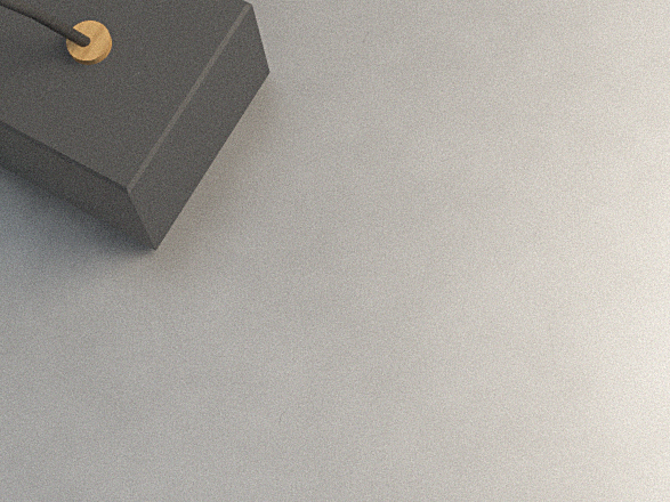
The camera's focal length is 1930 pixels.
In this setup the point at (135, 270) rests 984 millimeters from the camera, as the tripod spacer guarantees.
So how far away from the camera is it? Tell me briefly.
The point at (135, 270) is at a depth of 984 millimeters.

